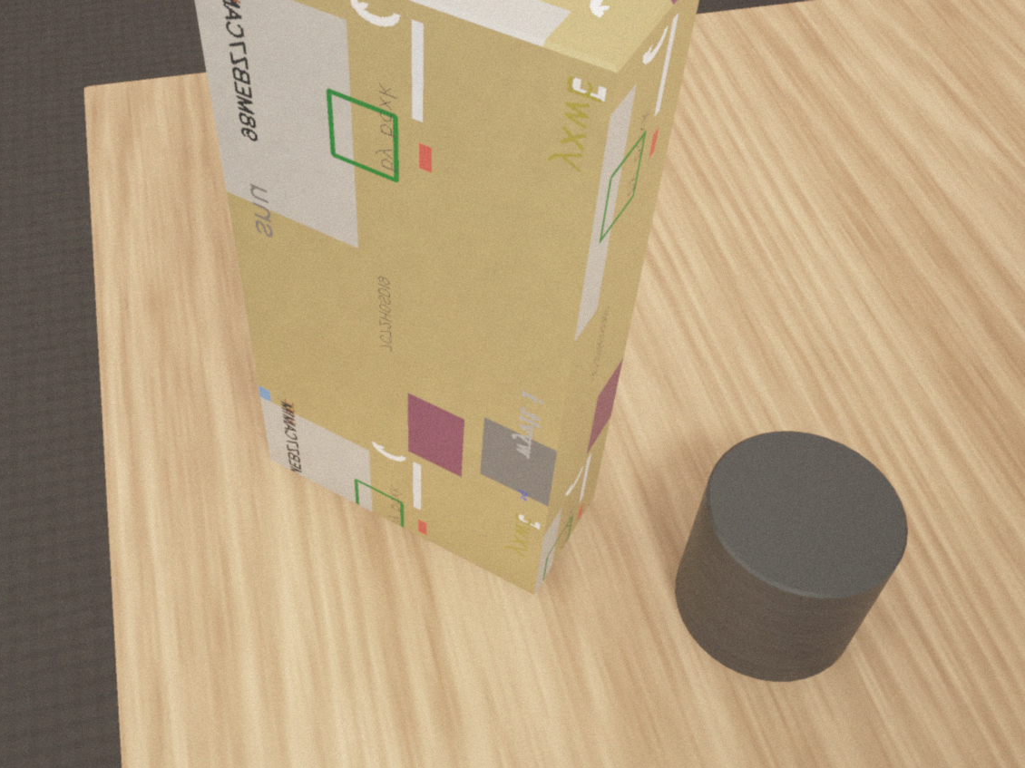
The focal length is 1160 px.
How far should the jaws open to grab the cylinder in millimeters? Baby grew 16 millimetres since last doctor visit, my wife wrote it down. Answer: Around 45 millimetres across.
